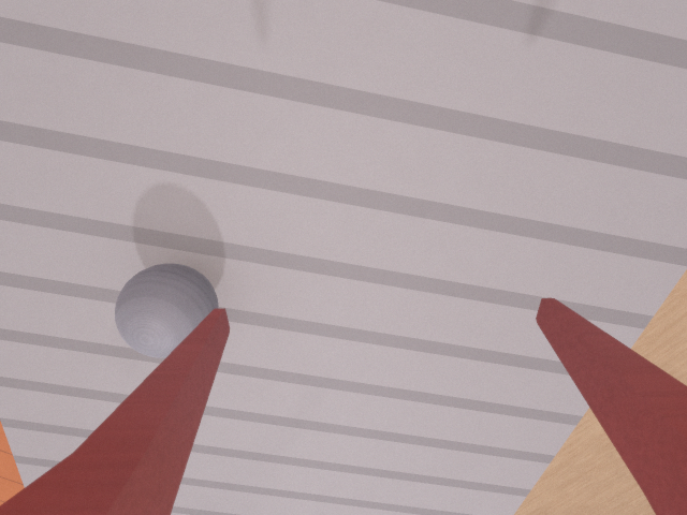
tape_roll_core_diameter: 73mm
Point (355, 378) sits 199mm from the camera.
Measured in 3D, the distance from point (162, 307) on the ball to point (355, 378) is 108mm.
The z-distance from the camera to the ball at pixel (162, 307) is 138mm.
